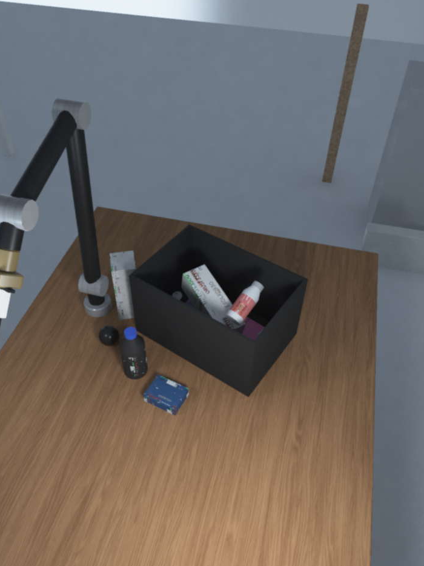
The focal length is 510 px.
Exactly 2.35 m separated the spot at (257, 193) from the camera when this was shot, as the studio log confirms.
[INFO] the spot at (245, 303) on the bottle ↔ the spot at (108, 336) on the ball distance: 0.3 m.
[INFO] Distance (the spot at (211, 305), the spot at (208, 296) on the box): 0.02 m.
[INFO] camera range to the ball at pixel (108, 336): 1.05 m.
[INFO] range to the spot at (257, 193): 2.35 m.
